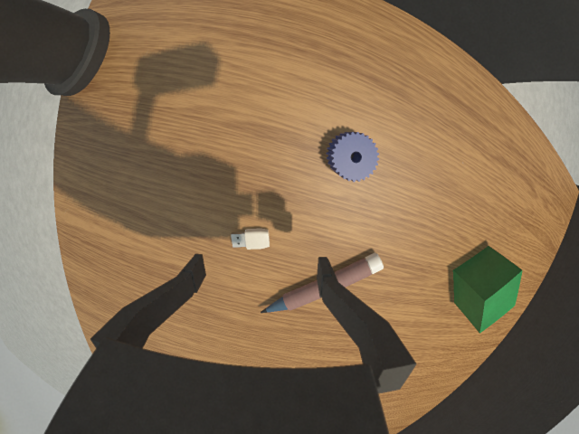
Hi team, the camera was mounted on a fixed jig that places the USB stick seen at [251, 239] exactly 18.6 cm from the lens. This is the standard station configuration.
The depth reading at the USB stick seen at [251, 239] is 18.6 cm.
